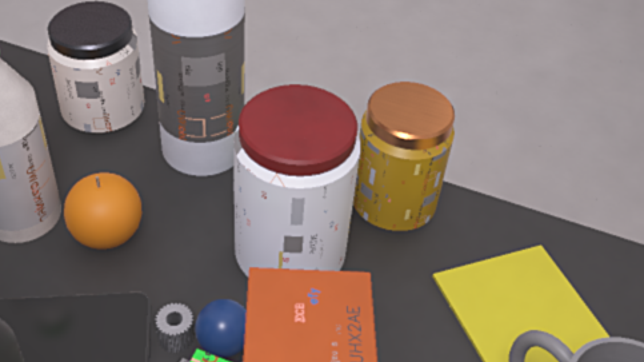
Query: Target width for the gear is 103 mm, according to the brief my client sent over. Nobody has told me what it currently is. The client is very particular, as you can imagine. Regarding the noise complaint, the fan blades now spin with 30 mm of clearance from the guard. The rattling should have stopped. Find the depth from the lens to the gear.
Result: Around 534 mm.
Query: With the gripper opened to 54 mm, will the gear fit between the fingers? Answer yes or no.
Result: Yes.
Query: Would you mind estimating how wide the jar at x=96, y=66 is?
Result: Around 76 mm.
